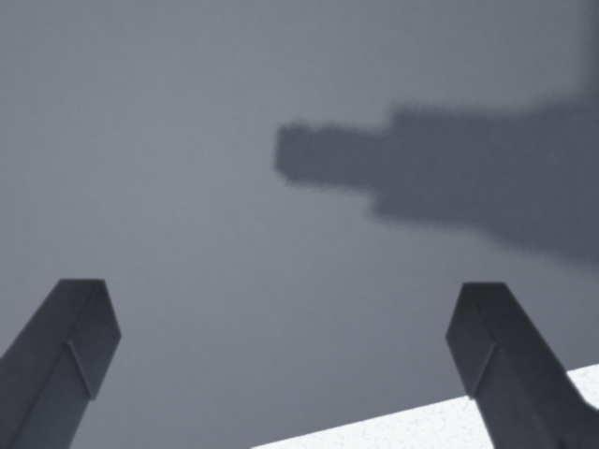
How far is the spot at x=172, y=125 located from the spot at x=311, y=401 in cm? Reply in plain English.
About 17.3 cm.
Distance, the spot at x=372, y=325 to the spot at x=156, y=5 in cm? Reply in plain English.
It comes to 18.4 cm.
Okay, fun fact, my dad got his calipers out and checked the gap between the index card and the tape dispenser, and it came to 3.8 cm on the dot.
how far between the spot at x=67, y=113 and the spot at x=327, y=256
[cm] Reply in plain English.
It's about 14.2 cm.
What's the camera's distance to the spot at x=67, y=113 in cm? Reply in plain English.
Roughly 20.3 cm from the viewpoint.
